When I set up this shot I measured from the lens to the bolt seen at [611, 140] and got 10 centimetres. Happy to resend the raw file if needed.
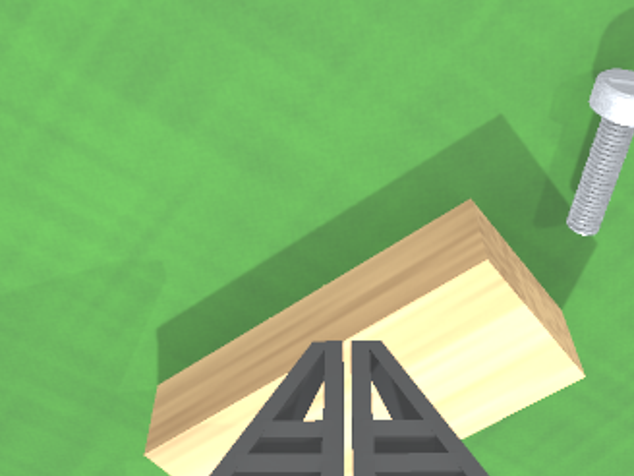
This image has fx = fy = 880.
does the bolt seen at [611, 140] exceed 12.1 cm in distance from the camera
no

